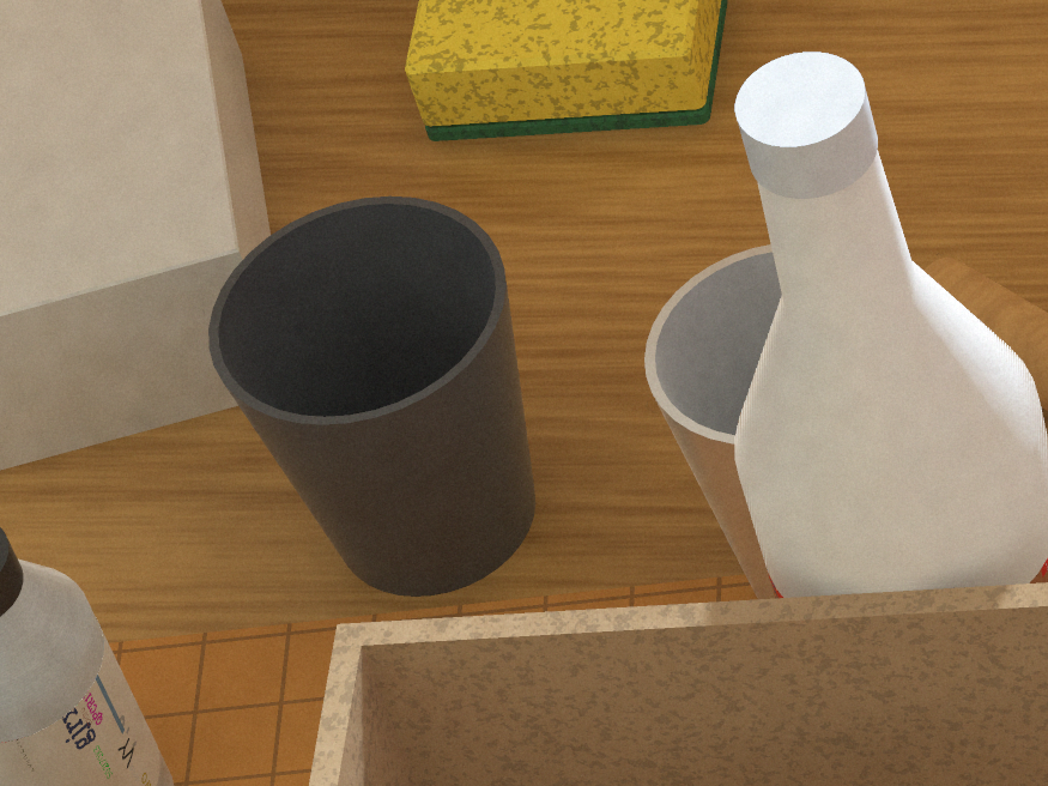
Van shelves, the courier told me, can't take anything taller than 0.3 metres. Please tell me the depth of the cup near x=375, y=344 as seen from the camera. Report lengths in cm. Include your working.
Physical size ≈ 8.0 cm
Edges: (282, 469), (510, 317)
Apparent size = √((510 - 282)² + (469 - 317)²) = 274 px
Focal length ≈ 4670 px
Distance from the camera = focal length × physical size / apparent size = 4670 × 8.0 / 274 = 136.4 cm
